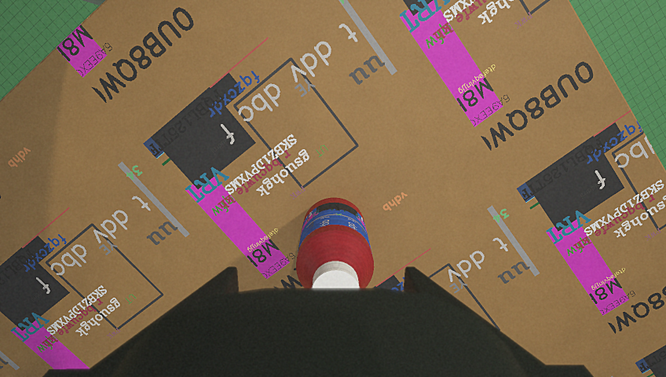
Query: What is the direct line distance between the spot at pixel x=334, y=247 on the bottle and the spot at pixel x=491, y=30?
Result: My estimate is 21.3 cm.
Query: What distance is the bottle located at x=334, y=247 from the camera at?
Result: The camera is 27 cm from the bottle located at x=334, y=247.
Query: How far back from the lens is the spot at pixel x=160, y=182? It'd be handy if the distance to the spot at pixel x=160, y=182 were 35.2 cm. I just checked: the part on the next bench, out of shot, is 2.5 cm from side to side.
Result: Somewhere near 35.1 cm.
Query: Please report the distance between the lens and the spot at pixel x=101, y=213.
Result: Depth: 35.8 cm.
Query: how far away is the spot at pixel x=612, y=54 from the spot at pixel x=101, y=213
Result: I'd say 105.1 cm.
